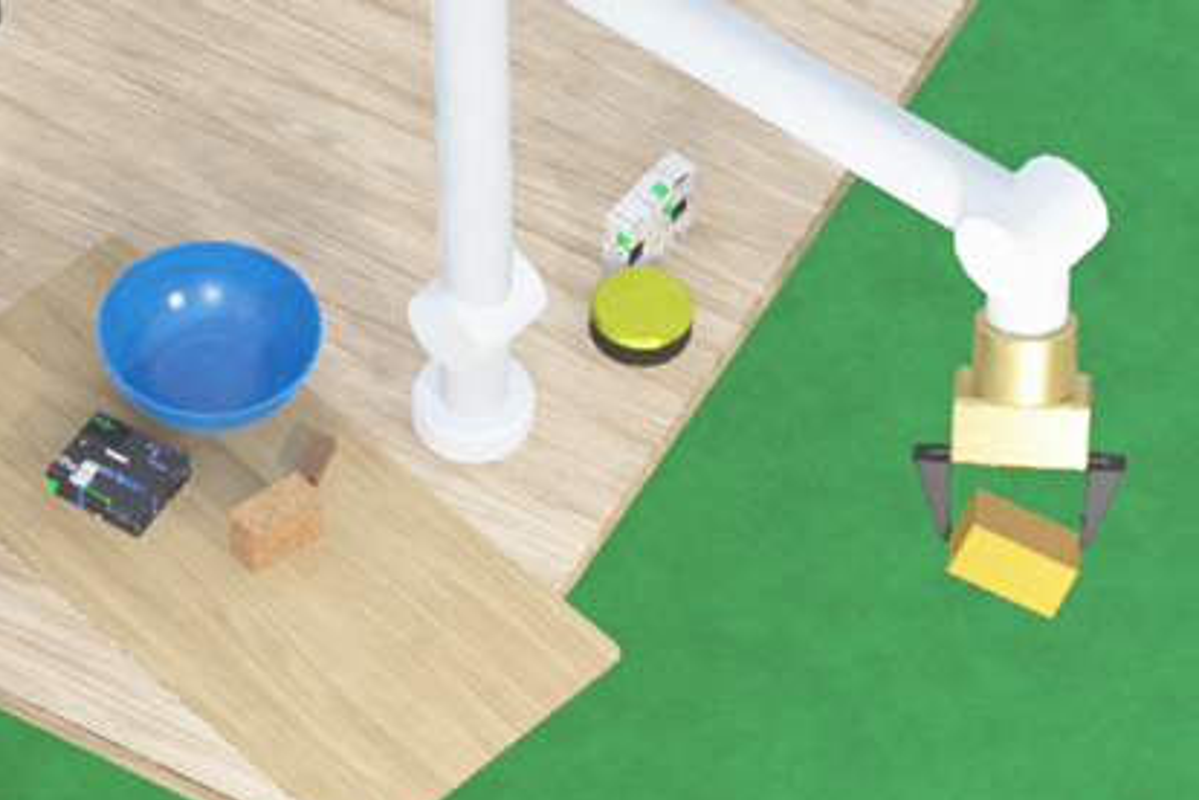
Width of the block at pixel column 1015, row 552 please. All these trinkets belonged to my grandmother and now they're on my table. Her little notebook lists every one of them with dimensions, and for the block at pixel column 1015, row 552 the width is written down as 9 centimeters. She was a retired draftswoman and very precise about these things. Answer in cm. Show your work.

Real size ≈ 9.0 cm (given)
Answer: 9.0 cm
